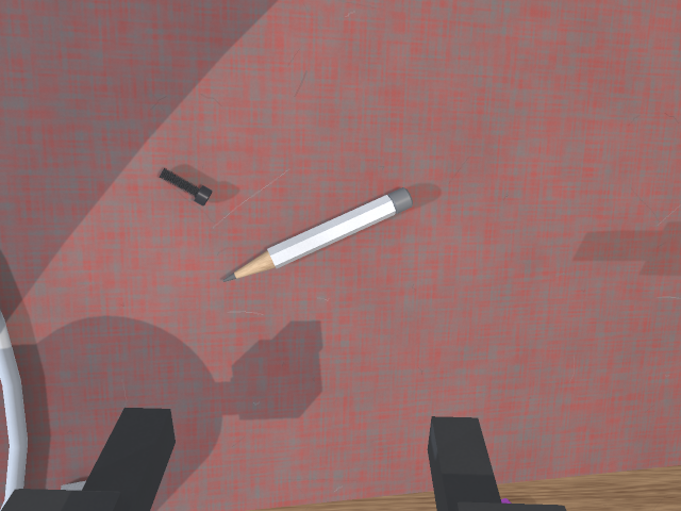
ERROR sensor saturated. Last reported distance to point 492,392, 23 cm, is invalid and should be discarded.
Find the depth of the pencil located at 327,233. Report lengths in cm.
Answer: 24.3
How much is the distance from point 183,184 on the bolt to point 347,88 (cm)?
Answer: 8
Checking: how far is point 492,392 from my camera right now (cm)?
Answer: 28.5
